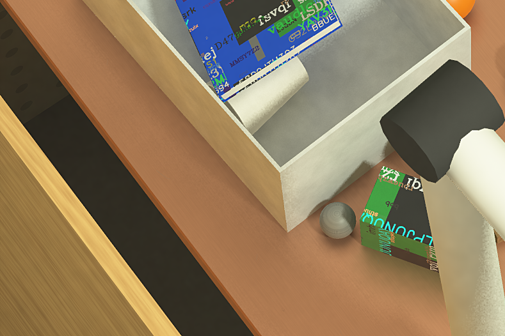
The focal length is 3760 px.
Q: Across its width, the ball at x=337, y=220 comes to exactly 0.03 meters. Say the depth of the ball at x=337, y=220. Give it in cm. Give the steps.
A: True size = 3.0 cm (your figure)
Opposite edges: (319, 220), (355, 220)
Size in pixels = 355 - 319 = 36 px
Depth = focal length * true size / size in pixels = 3760 * 3.0 / 36 = 313.3 cm
